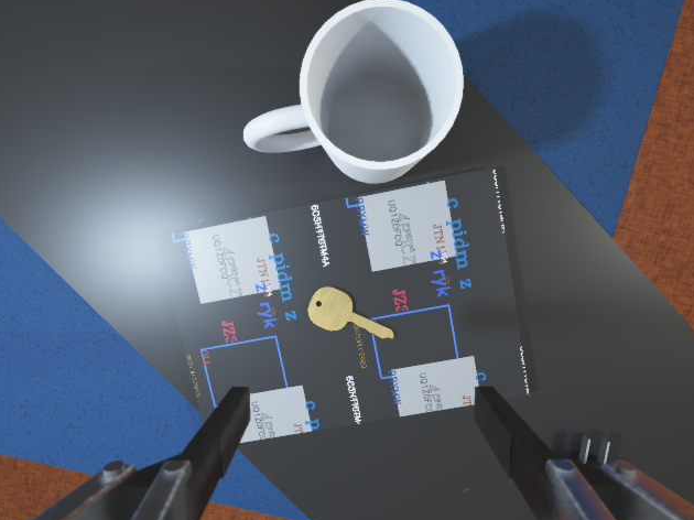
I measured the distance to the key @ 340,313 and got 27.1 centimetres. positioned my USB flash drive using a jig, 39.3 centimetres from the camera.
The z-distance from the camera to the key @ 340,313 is 27.1 centimetres.
